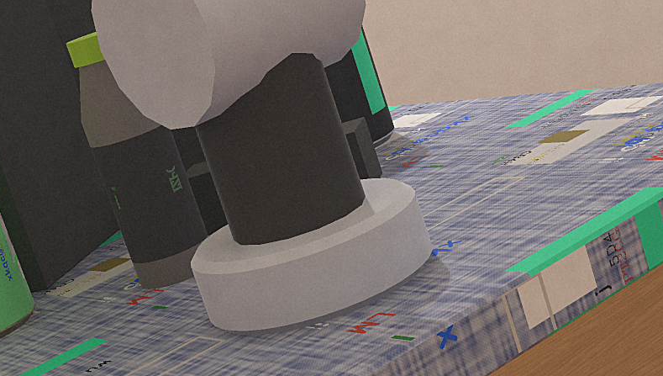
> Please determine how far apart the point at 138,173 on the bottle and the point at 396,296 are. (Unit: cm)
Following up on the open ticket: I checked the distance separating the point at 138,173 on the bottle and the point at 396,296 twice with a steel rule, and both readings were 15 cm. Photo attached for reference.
I'll go with the given 15 centimeters.
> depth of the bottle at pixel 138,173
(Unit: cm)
The camera is 58.9 centimeters from the bottle at pixel 138,173.
